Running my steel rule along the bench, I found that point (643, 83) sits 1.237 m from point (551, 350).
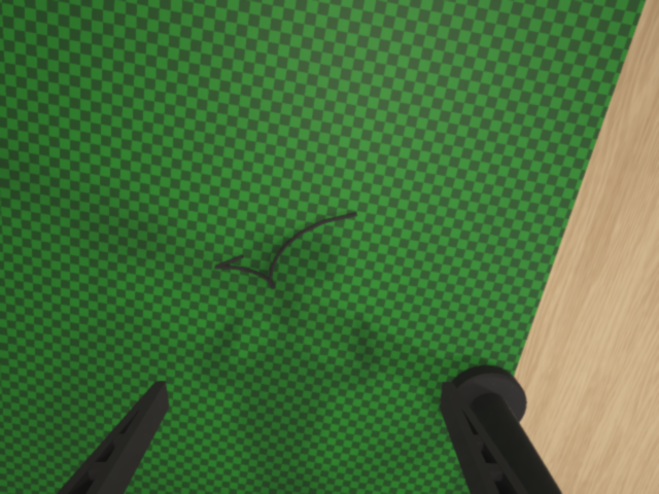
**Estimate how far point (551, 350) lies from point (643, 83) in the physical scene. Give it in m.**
1.237 m

